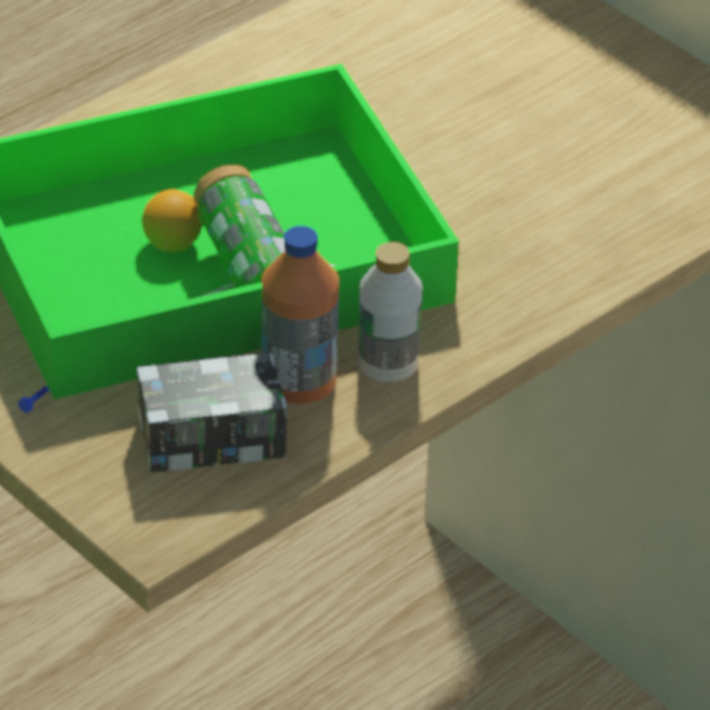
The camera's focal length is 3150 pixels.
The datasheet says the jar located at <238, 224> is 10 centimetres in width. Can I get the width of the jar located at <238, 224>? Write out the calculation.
Physical size ≈ 10.0 cm, as given
No estimate is needed, so the answer is 10.0 cm.
